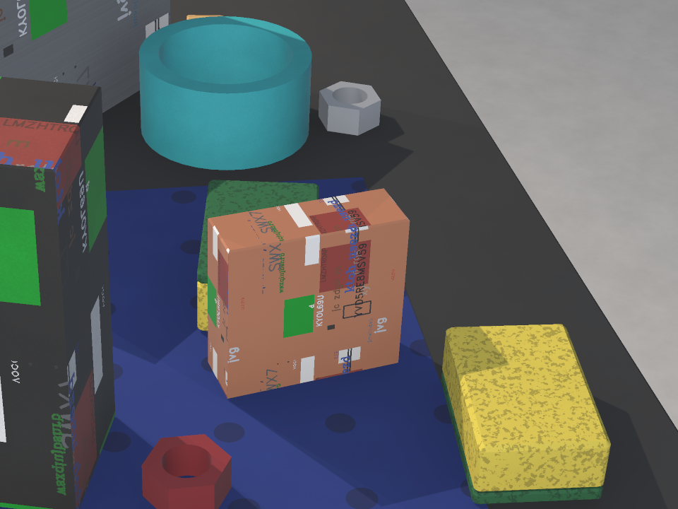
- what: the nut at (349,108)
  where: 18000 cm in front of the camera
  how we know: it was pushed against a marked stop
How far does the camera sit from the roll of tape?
85.8 cm.
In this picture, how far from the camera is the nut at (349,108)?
It looks closer to 91 cm, so I'd double-check that 18000 cm.
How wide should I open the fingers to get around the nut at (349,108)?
3.6 cm.
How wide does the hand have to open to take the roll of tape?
9.5 cm.
